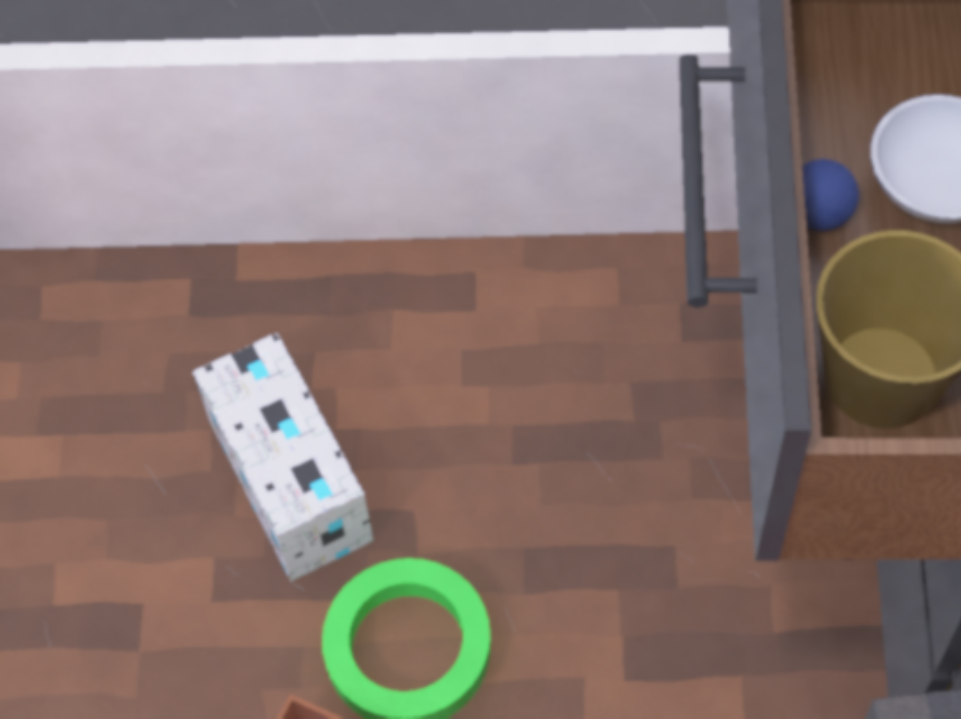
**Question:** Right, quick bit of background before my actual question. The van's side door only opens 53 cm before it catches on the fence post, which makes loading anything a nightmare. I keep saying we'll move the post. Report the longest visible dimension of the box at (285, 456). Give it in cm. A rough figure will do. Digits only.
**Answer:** 16

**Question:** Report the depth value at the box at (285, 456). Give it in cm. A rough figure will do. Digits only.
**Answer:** 131

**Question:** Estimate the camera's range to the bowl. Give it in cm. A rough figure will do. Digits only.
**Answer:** 112

